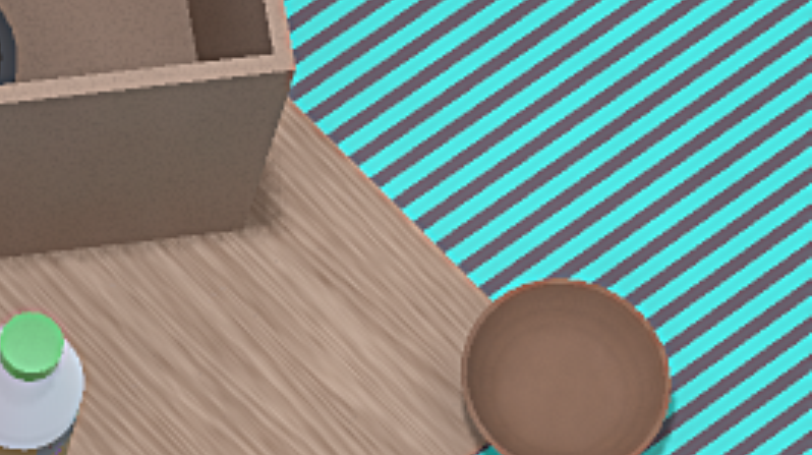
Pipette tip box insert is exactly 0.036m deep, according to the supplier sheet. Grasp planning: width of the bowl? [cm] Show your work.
Distance ≈ 250.7 cm
Endpoints: (492, 304), (639, 451)
Apparent size = sqrt((639 - 492)^2 + (451 - 304)^2) = 208 px
Focal length ≈ 4960 px
True size = distance * apparent size / focal length = 250.7 * 208 / 4960 = 10.5 cm
